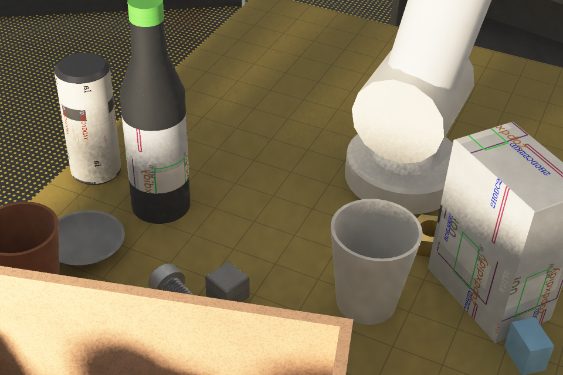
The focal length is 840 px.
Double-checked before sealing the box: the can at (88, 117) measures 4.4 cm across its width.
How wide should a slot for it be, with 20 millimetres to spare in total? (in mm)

It works out to 64 millimetres.

